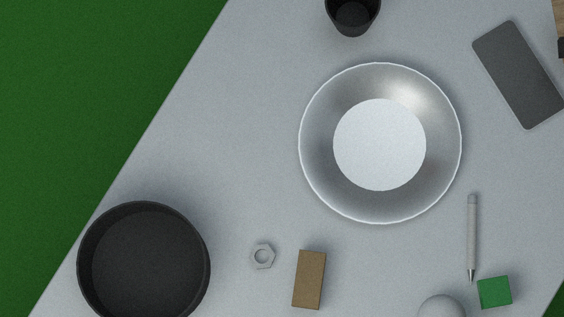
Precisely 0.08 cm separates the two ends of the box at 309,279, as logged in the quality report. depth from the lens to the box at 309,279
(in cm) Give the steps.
0.08 cm can't be right, so I'll go by the picture.
Actual size ~ 7.7 cm
Edge pixels: (304, 308), (313, 251)
Size in pixels = sqrt((313 - 304)**2 + (308 - 251)**2) = 58 px
Focal length ~ 1530 px
Depth = focal length * actual size / size in pixels = 1530 * 7.7 / 58 = 203.1 cm
